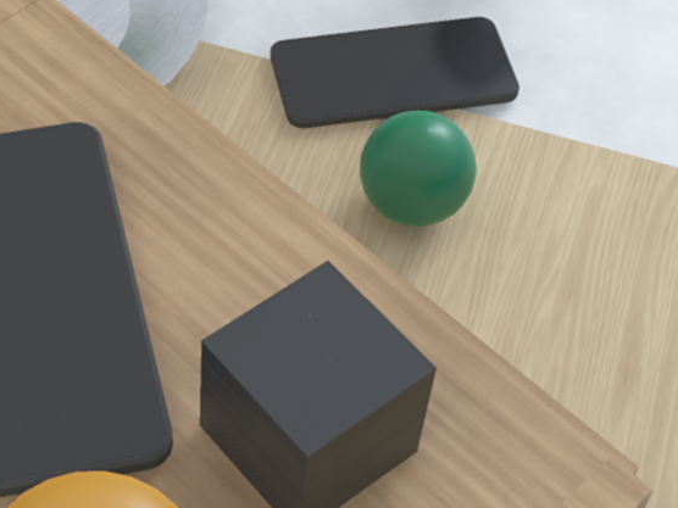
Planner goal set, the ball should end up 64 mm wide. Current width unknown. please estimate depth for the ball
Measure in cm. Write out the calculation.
True size ≈ 6.5 cm
Edges: (360, 168), (476, 168)
Size in the image = 476 - 360 = 116 px
Focal length ≈ 1630 px
Depth = focal length × true size / size in the image = 1630 × 6.5 / 116 = 91.3 cm
